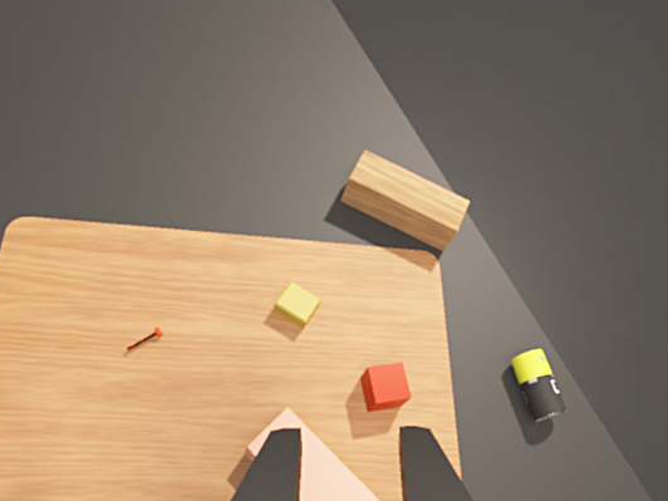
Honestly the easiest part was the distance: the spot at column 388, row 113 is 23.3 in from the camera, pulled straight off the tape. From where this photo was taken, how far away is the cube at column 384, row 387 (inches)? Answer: The cube at column 384, row 387 sits 16.8 in from the camera.
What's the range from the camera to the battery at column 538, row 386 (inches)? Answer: The camera sees the battery at column 538, row 386 at a depth of 17.9 in.
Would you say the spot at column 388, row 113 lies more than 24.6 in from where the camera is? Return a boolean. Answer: false
